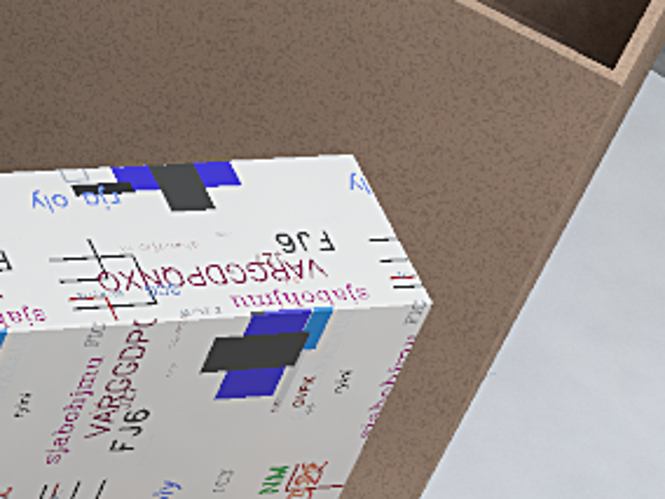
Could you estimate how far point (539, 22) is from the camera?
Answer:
2.06 meters
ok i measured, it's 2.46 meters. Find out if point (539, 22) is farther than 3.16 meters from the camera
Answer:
no
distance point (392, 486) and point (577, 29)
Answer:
0.35 meters
